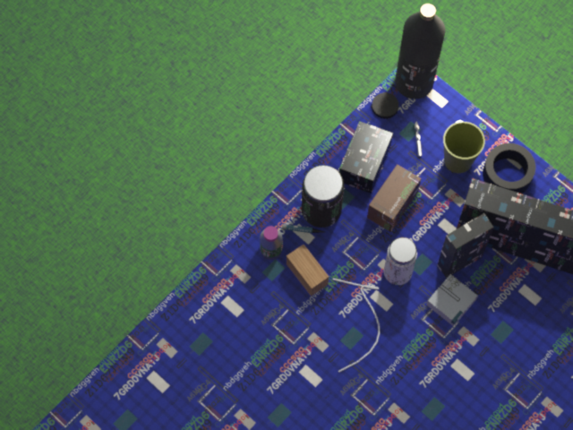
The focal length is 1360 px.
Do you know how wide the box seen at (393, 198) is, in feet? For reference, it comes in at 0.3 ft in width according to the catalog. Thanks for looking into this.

0.3 ft

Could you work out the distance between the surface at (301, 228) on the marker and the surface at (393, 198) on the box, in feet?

0.9 ft

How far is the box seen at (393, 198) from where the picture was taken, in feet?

13 ft

